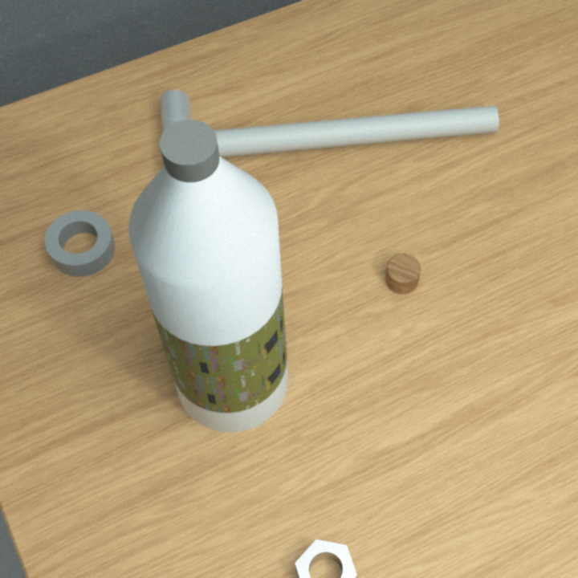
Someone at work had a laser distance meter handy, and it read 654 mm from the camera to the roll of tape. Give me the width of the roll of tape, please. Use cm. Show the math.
Distance from the camera = 65.4 cm (given)
Endpoints: (49, 253), (111, 233)
Size in the image = sqrt((111 - 49)^2 + (253 - 233)^2) = 65 px
Focal length: about 1000 px
Physical size = distance from the camera * size in the image / focal length = 65.4 * 65 / 1000 = 4.3 cm
